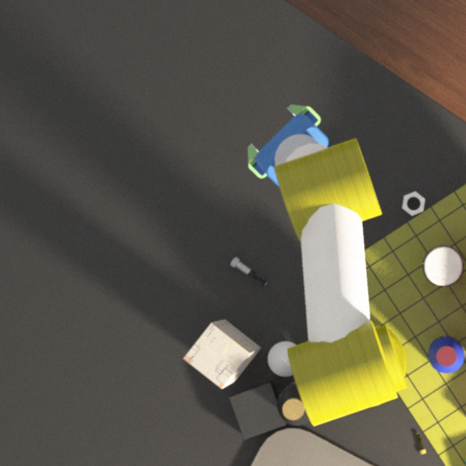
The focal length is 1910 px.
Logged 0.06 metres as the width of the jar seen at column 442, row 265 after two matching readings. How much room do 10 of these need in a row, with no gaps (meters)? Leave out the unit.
0.6
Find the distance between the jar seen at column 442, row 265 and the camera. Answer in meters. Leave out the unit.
2.79
